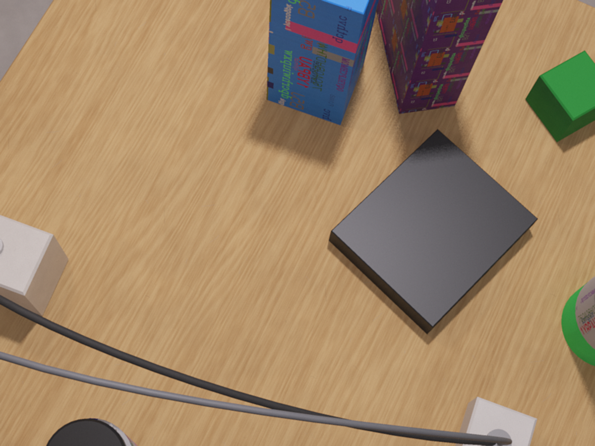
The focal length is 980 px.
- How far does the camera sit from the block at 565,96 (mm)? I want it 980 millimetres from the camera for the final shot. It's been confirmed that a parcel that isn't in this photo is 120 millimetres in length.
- 881 millimetres
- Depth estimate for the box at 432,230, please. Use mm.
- 859 millimetres
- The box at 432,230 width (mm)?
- 142 millimetres
